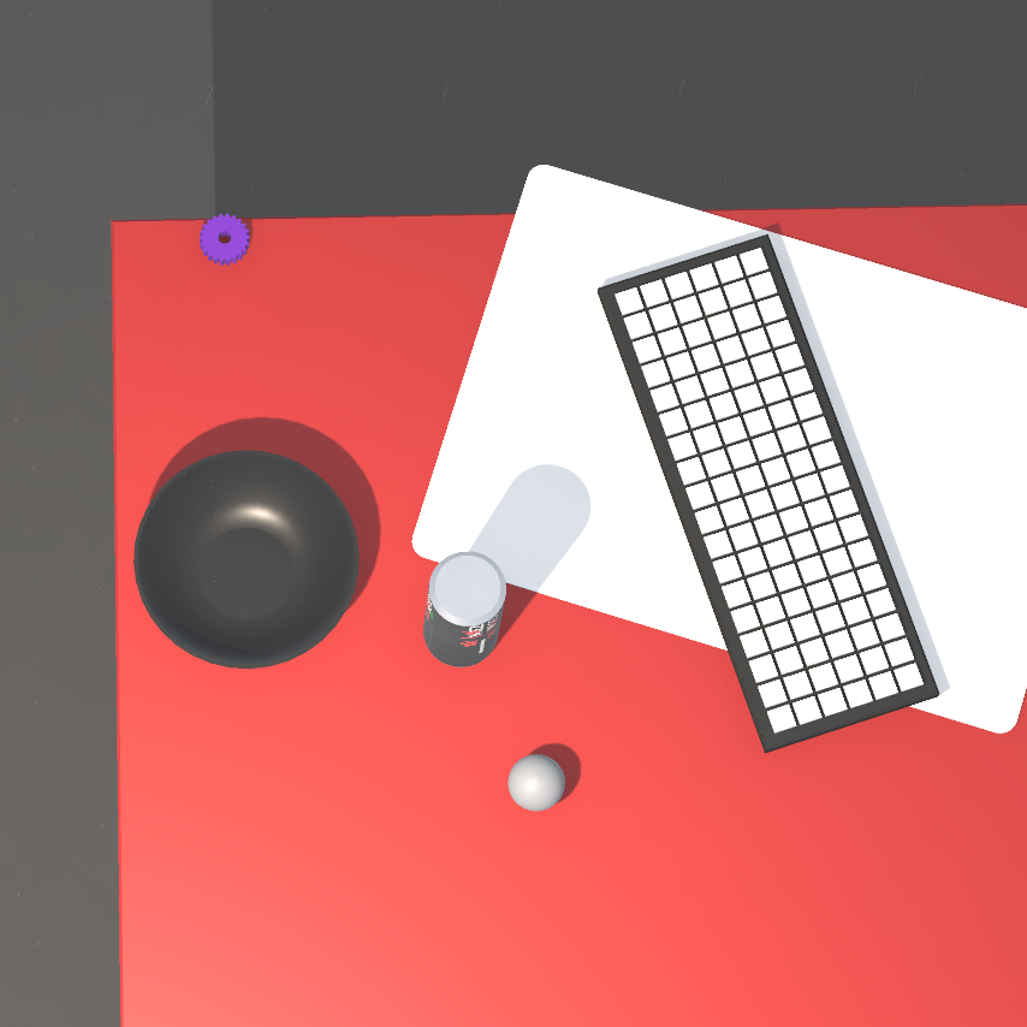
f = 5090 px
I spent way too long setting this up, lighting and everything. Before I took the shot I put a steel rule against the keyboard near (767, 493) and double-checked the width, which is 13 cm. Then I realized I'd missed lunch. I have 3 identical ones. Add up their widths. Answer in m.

0.39m.

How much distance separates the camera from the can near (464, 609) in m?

3.48m.

